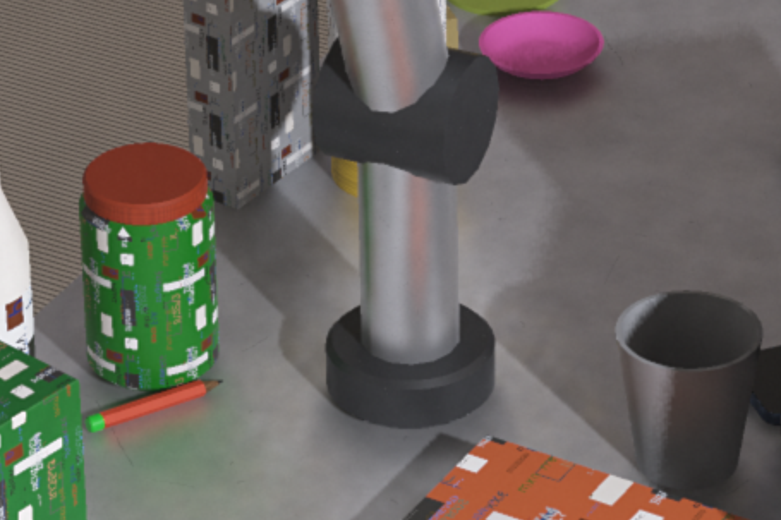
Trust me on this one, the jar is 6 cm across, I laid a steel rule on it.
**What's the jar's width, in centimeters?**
6 cm wide.

